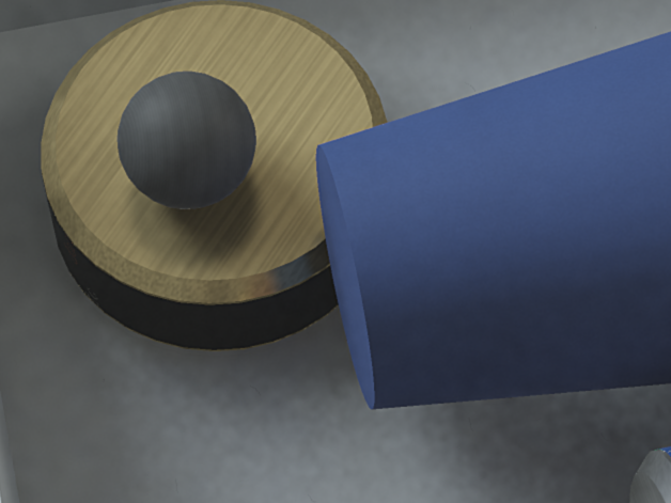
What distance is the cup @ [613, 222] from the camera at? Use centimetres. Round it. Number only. 50
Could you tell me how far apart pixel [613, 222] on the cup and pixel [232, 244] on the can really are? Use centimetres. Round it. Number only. 10
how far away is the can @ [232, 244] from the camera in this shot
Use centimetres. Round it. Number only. 56
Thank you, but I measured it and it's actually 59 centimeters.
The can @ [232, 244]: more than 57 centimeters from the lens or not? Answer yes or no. Yes.
